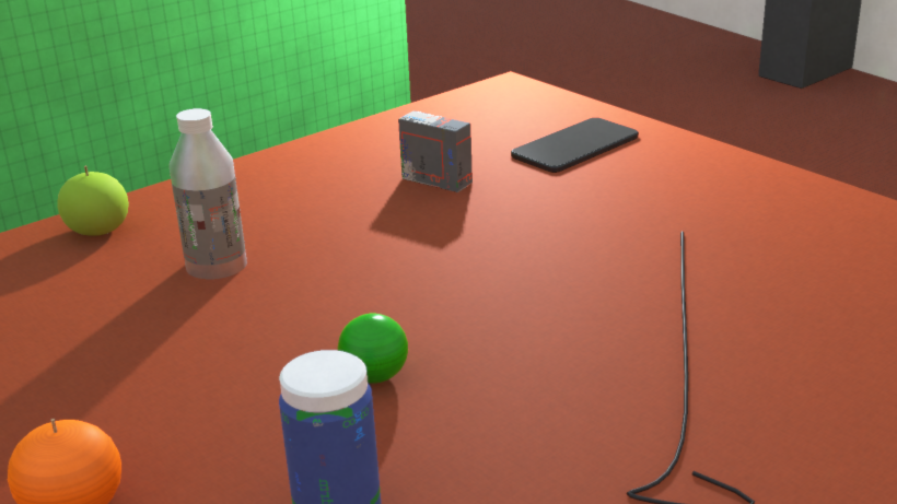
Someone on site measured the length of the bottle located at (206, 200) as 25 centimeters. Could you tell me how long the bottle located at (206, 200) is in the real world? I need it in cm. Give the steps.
Actual span ≈ 25.0 cm, as given
So the length is 25.0 cm.
